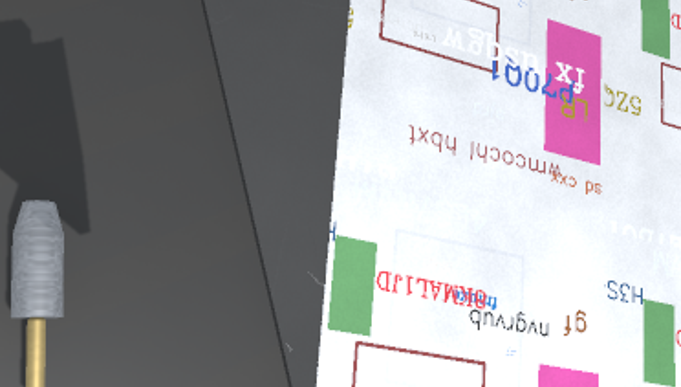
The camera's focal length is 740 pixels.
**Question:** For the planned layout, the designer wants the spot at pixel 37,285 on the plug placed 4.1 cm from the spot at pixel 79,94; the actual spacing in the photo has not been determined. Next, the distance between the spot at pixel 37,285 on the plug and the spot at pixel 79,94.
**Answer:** ~4.8 cm.

